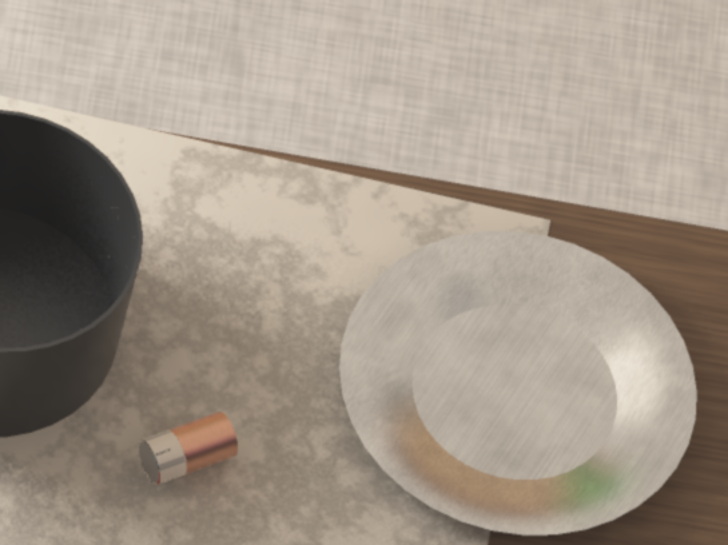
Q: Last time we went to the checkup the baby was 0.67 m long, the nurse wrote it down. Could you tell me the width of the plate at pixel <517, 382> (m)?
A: 0.25 m
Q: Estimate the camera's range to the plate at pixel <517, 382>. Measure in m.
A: 4.52 m
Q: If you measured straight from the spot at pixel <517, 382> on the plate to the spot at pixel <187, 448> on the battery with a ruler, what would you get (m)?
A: 0.25 m
